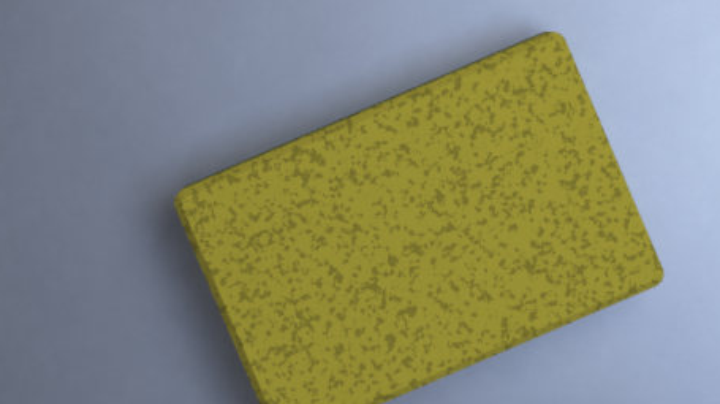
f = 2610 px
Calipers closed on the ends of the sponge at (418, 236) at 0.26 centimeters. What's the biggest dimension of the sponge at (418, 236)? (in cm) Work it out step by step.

0.26 centimeters can't be right, so I'll go by the picture.
Depth ≈ 68.9 cm
Edge pixels: (225, 319), (613, 153)
Span in pixels = √((613 - 225)² + (319 - 153)²) = 422 px
True span = depth × span in pixels / focal length = 68.9 × 422 / 2610 = 11.1 cm
